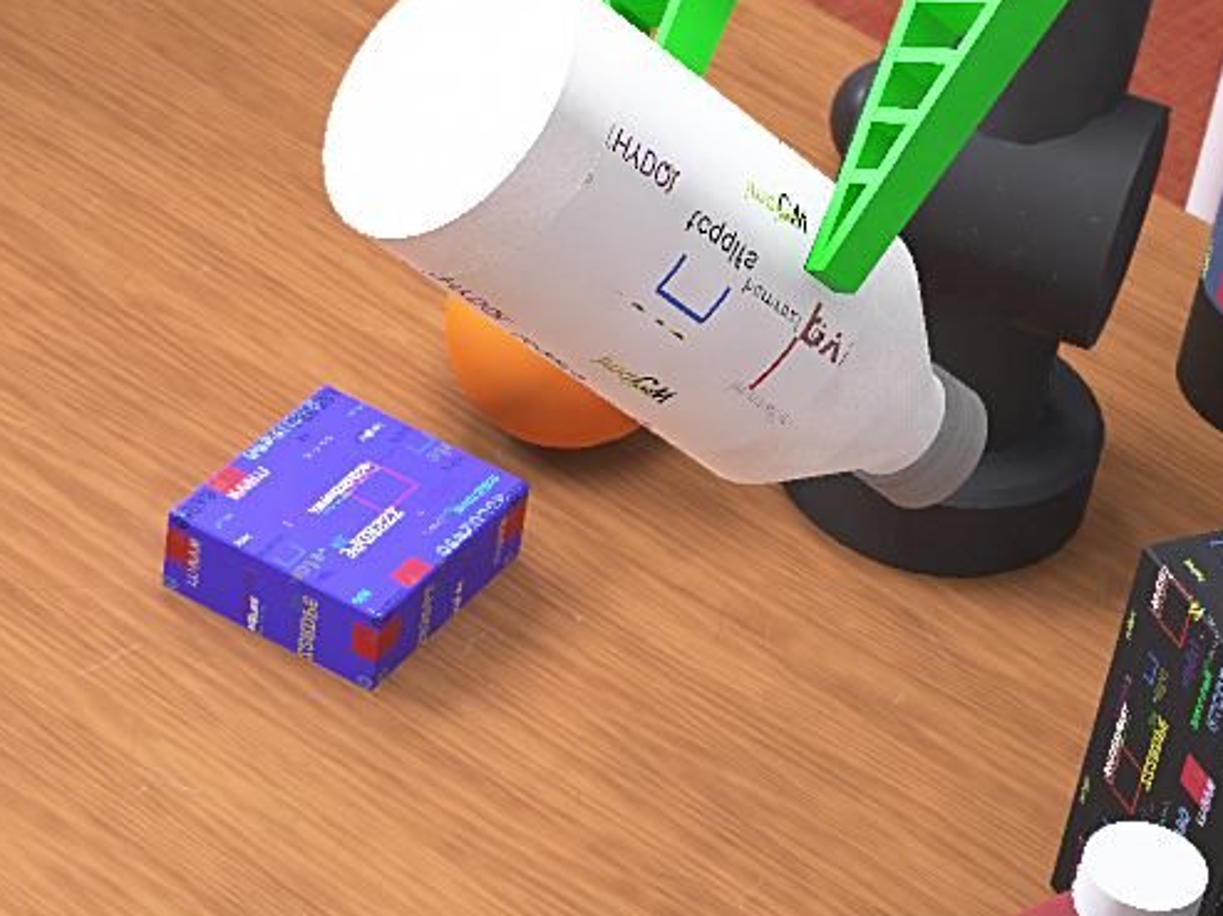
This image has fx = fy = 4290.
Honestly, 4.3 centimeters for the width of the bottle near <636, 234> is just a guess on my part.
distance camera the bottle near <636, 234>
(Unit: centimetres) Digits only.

82.9

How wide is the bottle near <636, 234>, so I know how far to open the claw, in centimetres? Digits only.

6.1

